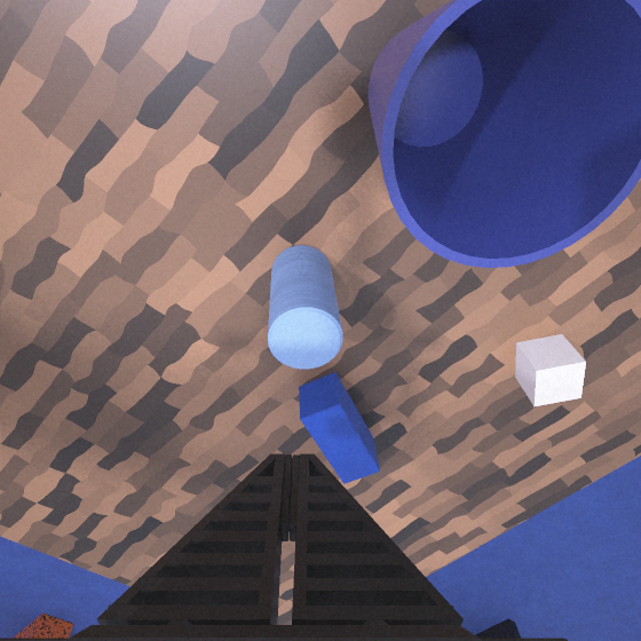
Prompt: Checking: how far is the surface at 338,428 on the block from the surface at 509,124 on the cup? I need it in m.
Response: approx 0.174 m

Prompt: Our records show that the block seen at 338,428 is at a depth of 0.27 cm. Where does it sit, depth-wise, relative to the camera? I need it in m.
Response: That 0.27 cm doesn't fit this picture. I'd estimate 0.27 m.

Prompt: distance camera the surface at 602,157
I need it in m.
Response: I'd say 0.139 m.

